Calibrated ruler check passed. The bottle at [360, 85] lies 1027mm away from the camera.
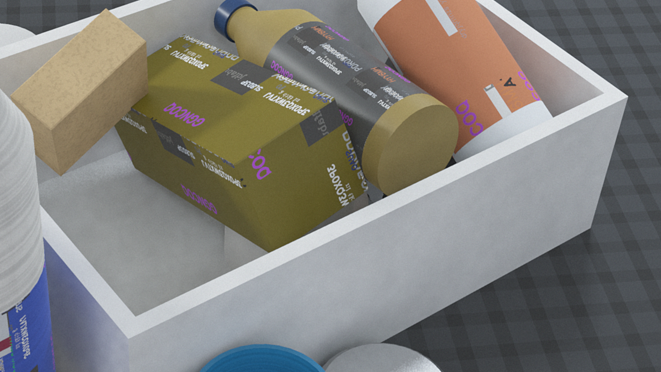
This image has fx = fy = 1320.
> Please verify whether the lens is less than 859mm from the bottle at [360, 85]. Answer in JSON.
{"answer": false}
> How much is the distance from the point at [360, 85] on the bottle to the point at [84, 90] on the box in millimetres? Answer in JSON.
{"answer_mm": 211}
